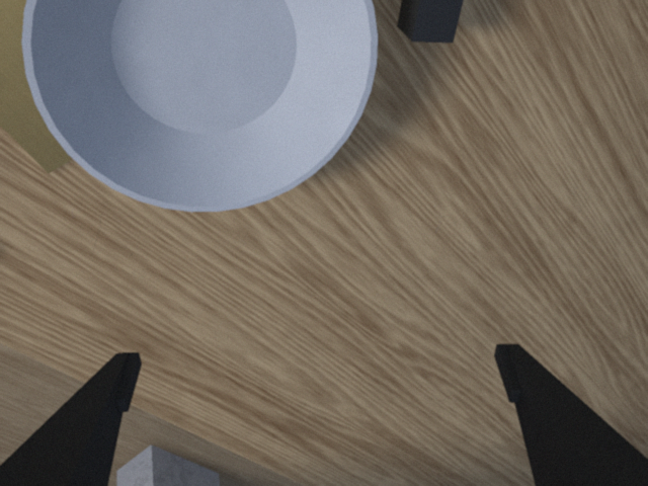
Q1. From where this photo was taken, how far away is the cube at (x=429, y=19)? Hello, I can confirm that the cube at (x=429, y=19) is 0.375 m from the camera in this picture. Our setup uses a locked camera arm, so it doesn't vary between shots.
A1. 0.375 m

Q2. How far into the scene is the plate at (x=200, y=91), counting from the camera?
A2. 0.388 m

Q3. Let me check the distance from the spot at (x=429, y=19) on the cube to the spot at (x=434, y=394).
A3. 0.404 m

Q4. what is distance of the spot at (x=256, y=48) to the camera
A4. 0.38 m

